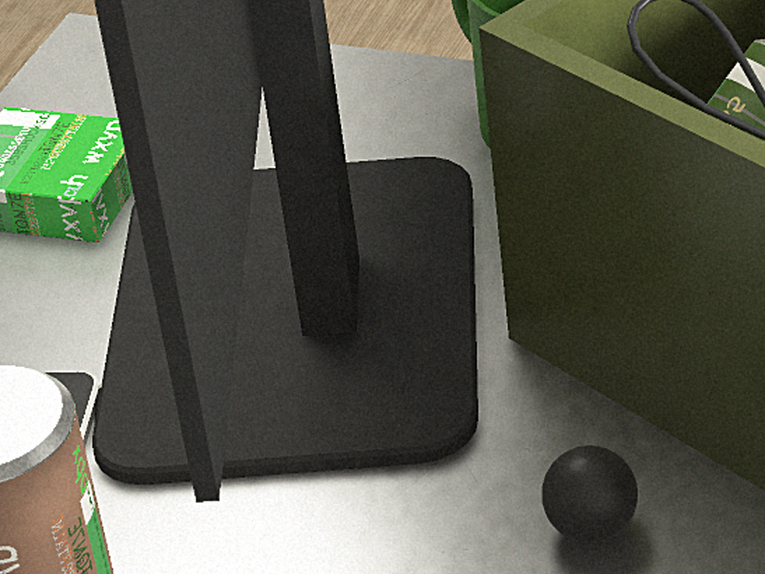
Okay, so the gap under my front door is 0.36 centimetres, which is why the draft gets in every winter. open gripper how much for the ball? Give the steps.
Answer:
Depth ≈ 97.5 cm
Opposite edges: (541, 494), (637, 494)
Size in the image = 637 - 541 = 96 px
Focal length ≈ 2390 px
Physical size = depth * size in the image / focal length = 97.5 * 96 / 2390 = 3.9 cm
